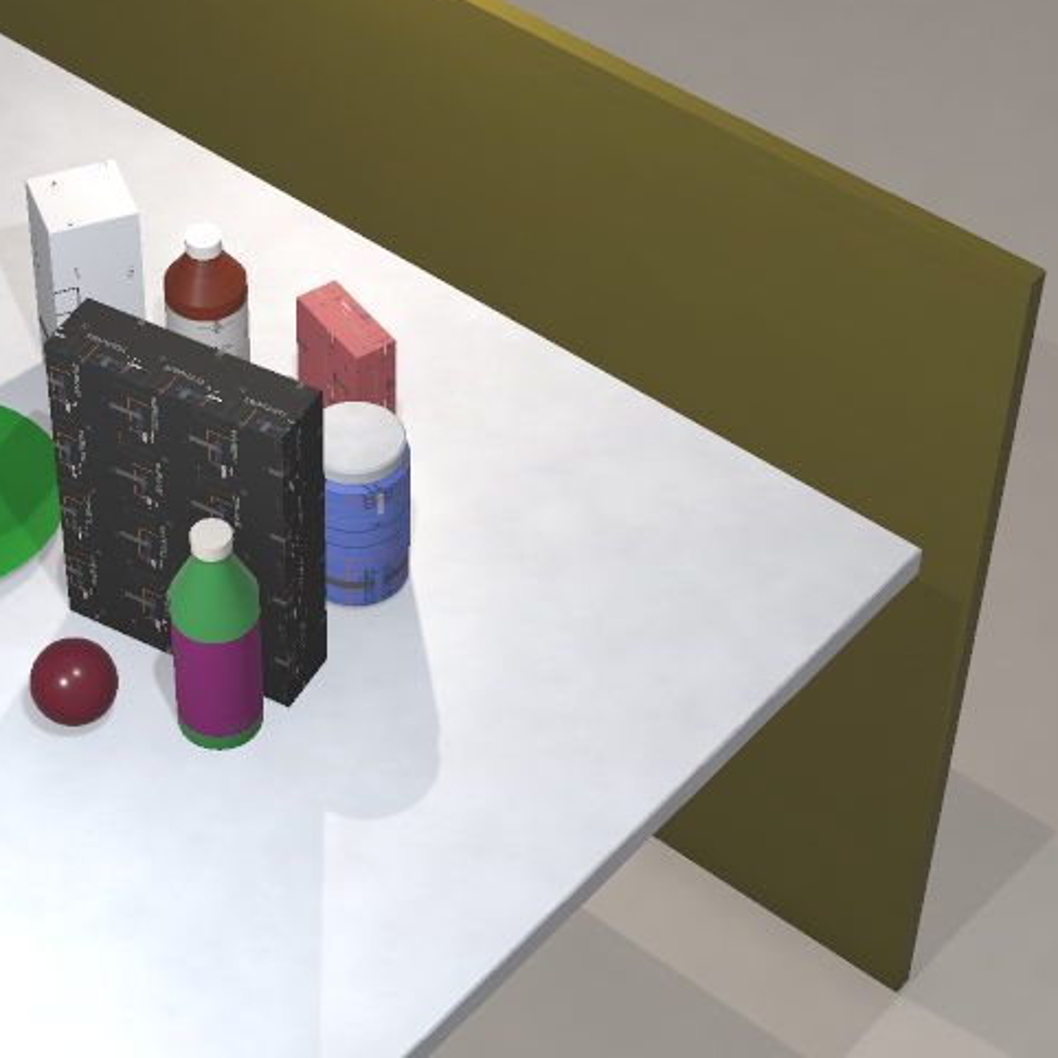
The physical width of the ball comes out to 0.06 metres.
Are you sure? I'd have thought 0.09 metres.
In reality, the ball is 0.06 metres wide.
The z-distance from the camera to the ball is 2.35 metres.
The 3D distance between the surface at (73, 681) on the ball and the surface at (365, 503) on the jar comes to 0.26 metres.
